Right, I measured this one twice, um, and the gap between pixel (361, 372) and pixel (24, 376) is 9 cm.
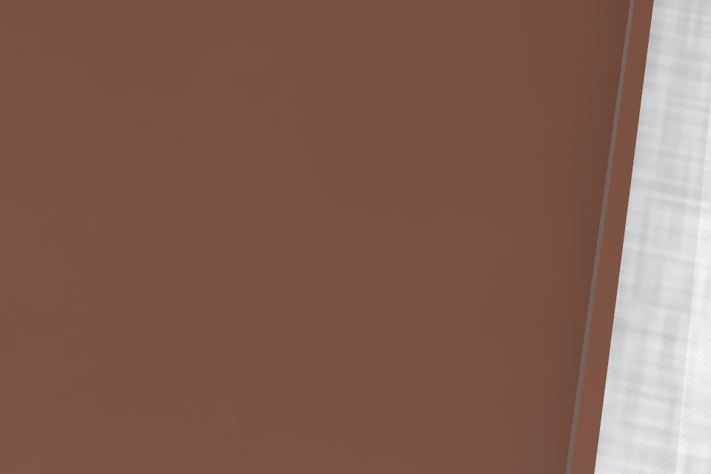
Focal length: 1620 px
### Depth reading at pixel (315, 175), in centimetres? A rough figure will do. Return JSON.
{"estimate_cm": 47}

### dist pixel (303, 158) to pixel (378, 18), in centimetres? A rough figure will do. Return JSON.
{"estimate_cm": 6}

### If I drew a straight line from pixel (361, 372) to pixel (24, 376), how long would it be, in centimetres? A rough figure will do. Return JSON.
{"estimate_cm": 9}

